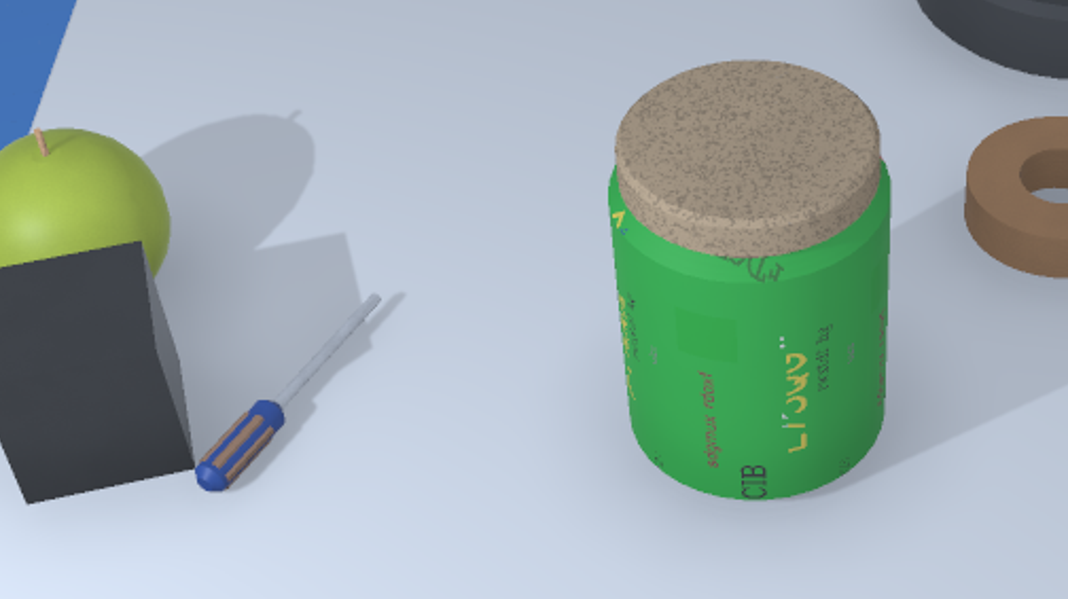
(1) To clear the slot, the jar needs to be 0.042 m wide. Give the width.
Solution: About 0.083 m.
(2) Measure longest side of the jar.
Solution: I make the jar about 0.14 m.
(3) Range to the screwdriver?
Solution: Somewhere near 0.714 m.
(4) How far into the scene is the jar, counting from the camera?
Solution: Somewhere near 0.622 m.
